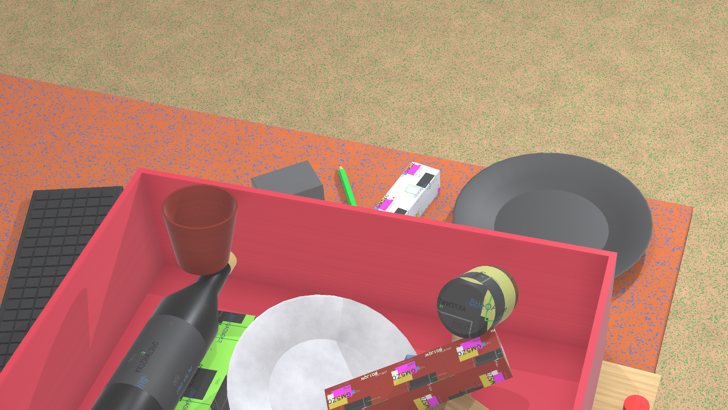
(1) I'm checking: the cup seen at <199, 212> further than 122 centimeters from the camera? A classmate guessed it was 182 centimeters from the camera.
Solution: Yes.
